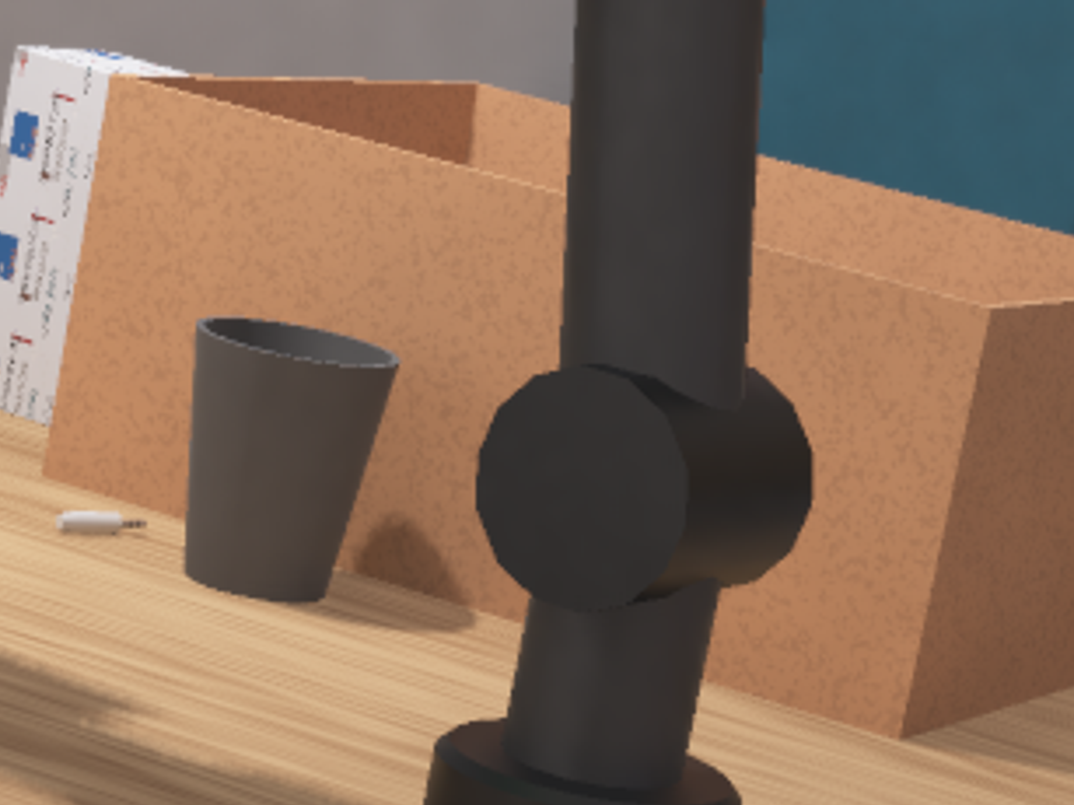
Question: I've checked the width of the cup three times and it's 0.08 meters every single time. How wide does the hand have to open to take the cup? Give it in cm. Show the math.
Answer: True span ~ 8.0 cm (as stated)
Answer: 8.0 cm
